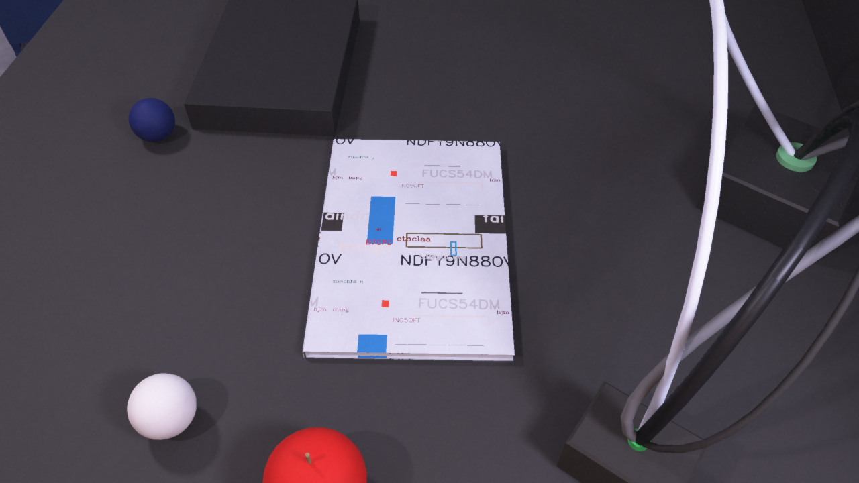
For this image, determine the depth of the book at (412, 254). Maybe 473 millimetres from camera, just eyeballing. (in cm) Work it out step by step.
True size: about 15.2 cm
Edge pixels: (317, 248), (507, 251)
Size in pixels = sqrt((507 - 317)^2 + (251 - 248)^2) = 190 px
Focal length: about 710 px
Depth = focal length * true size / size in pixels = 710 * 15.2 / 190 = 56.8 cm
